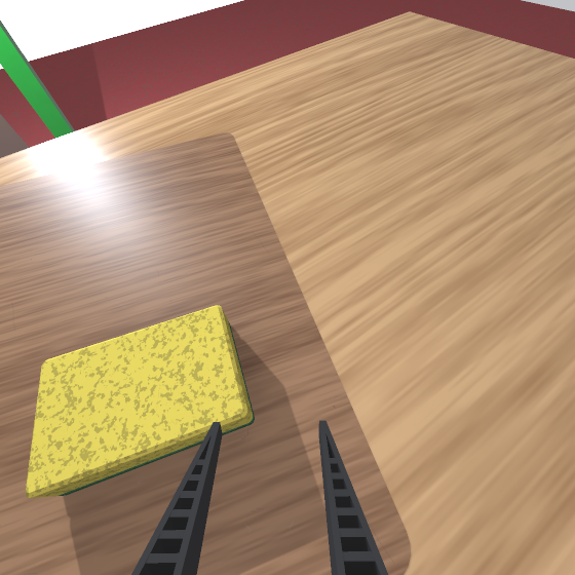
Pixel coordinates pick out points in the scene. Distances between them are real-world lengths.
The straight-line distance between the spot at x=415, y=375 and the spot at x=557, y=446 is 7.8 cm.
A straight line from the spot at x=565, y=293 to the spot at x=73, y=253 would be 39.6 cm long.
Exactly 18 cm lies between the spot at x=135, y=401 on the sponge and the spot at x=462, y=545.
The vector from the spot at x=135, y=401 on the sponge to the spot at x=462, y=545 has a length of 18 cm.
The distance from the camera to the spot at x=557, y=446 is 16.1 cm.
